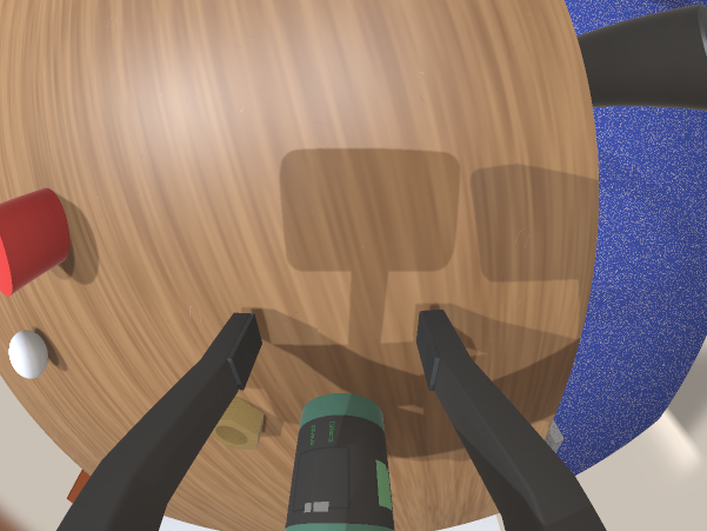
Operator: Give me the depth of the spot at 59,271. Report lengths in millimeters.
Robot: approximately 112mm
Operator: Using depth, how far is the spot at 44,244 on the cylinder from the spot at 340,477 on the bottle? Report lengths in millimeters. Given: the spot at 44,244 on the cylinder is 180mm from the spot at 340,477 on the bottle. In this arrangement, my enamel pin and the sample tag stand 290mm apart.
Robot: 180mm
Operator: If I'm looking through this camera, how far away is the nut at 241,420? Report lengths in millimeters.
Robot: approximately 130mm
